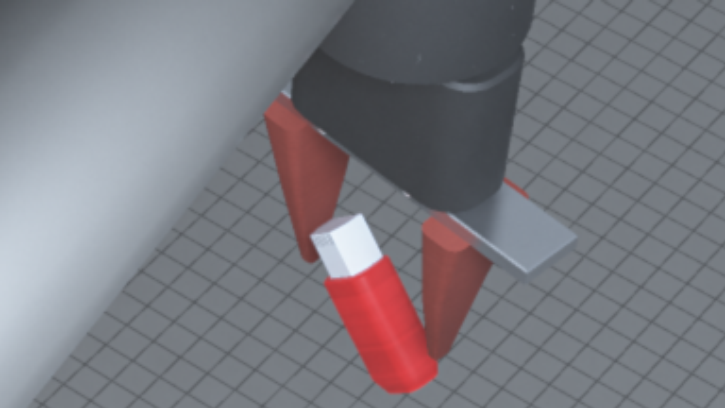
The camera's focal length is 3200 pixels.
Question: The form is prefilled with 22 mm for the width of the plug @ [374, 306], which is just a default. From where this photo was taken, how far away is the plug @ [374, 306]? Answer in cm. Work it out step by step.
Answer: Physical span ≈ 2.2 cm
Edge pixels: (342, 320), (404, 289)
Apparent span = √((404 - 342)² + (320 - 289)²) = 69 px
Distance from the camera = focal length · physical span / apparent span = 3200 · 2.2 / 69 = 102.0 cm
